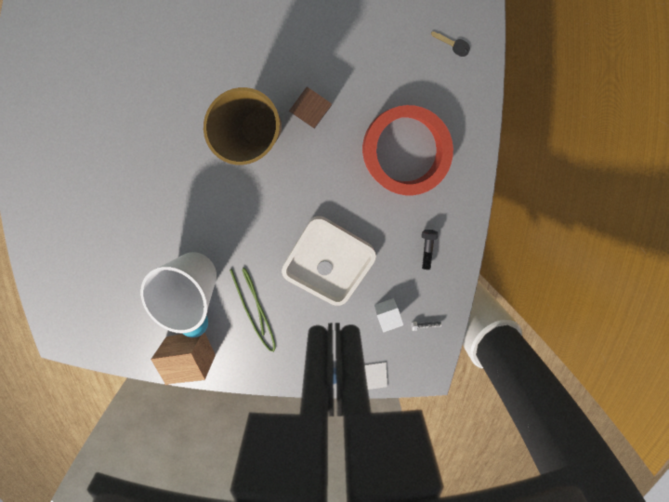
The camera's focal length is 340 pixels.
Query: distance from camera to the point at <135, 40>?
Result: 0.32 m or so.
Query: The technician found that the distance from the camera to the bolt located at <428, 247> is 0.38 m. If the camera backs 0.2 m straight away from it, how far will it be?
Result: That comes to 0.58 m.
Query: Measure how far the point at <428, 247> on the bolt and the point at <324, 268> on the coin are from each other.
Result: Straight line: 0.12 m.
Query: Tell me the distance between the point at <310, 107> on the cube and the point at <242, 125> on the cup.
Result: I get 0.08 m.
